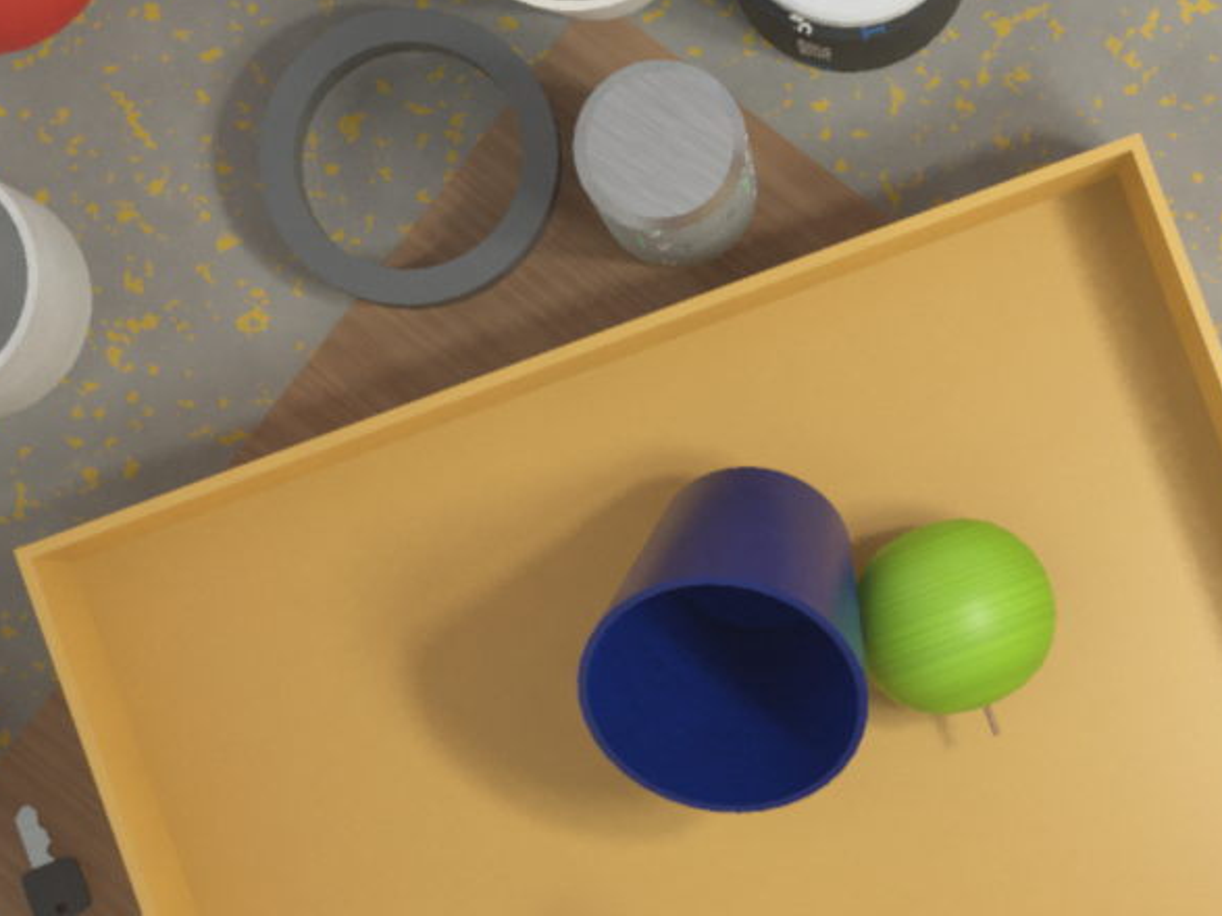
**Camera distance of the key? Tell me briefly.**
About 1.43 metres from the camera.

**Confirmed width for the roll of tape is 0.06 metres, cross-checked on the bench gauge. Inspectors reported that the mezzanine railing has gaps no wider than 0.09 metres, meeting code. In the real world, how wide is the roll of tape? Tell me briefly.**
It's 0.06 metres.

